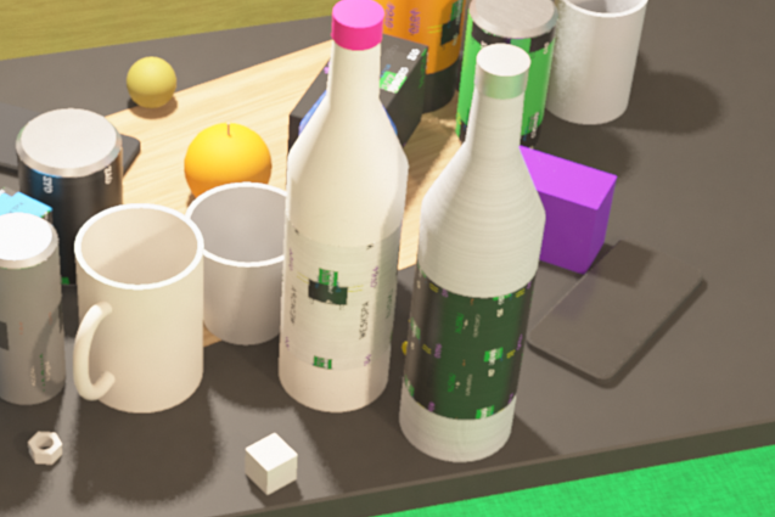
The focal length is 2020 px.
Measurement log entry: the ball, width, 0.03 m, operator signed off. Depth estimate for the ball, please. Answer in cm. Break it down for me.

True size = 3.0 cm, as given
Edge pixels: (134, 65), (168, 99)
Size in the image = √((168 − 134)² + (99 − 65)²) = 48 px
Depth = focal length × true size / size in the image = 2020 × 3.0 / 48 = 126.2 cm
